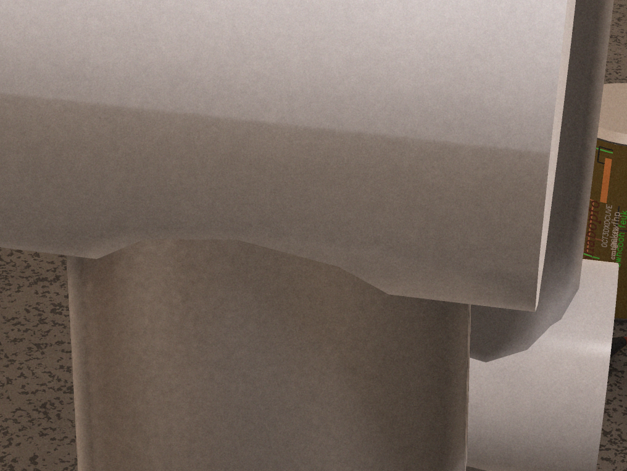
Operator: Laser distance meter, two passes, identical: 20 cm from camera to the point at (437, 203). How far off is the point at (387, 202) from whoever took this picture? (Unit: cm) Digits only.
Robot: 20.1
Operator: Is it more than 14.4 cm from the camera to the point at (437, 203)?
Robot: Yep
